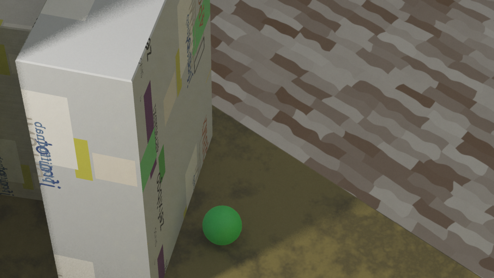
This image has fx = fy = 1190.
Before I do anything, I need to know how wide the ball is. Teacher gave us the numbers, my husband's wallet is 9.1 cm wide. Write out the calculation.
Distance from the camera ≈ 81.4 cm
Opposite edges: (202, 225), (241, 225)
Size in pixels = 241 − 202 = 39 px
Actual size = distance from the camera × size in pixels ÷ focal length = 81.4 × 39 ÷ 1190 = 2.7 cm
